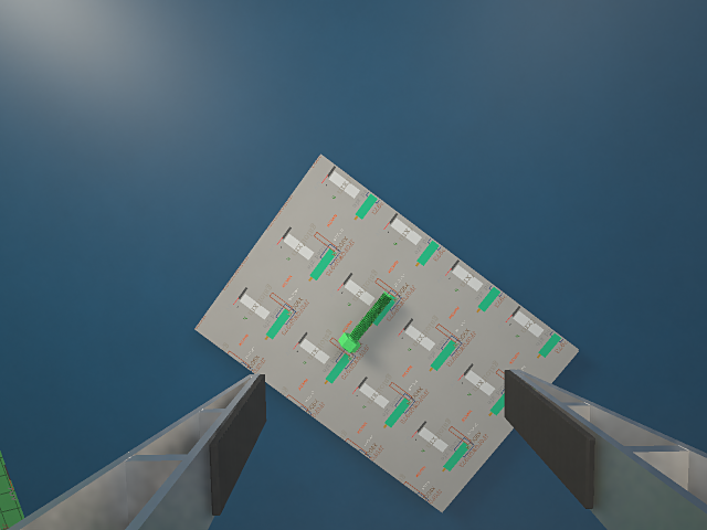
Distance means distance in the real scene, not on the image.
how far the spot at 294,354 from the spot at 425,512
Roughly 159mm
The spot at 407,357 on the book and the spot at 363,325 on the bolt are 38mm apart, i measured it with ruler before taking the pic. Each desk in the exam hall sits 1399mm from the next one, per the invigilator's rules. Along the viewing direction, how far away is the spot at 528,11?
Roughly 218mm
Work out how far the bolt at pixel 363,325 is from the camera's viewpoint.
Roughly 218mm
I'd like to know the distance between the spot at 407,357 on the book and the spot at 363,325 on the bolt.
38mm
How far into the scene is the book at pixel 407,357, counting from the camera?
Roughly 228mm
